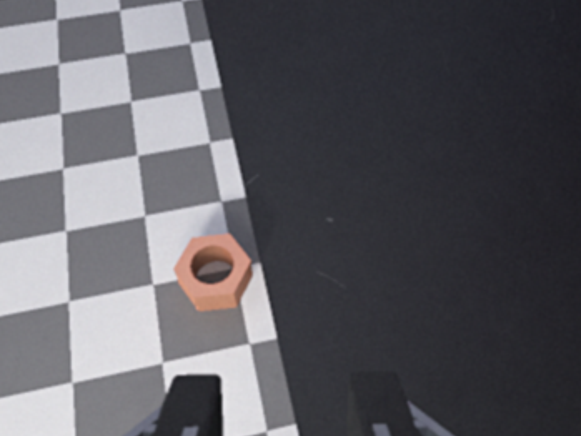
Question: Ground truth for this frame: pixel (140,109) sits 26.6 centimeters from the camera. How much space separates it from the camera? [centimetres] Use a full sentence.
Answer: Measured from the camera, pixel (140,109) is 26.6 centimeters away.

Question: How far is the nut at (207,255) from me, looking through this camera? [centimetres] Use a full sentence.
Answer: In camera coordinates, the nut at (207,255) has a depth of 21.9 centimeters.

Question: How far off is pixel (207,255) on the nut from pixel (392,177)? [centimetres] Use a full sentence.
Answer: Measured in 3D, the distance from pixel (207,255) on the nut to pixel (392,177) is 8.5 centimeters.

